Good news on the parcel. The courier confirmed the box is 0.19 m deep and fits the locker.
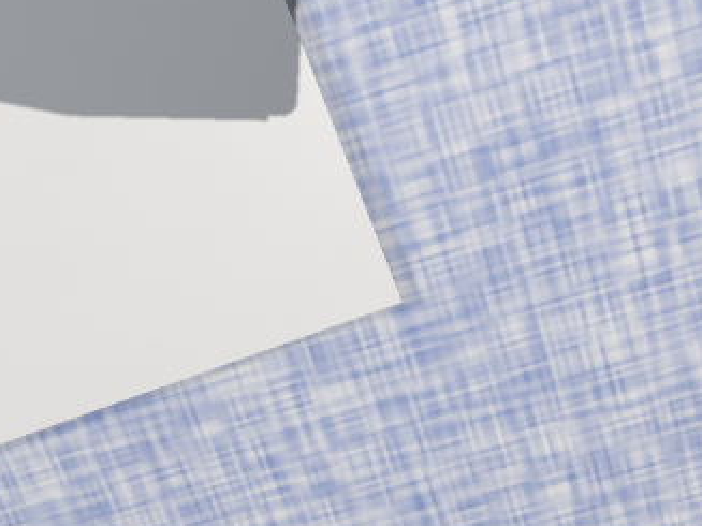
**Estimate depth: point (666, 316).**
about 0.226 m

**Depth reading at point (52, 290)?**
about 0.21 m

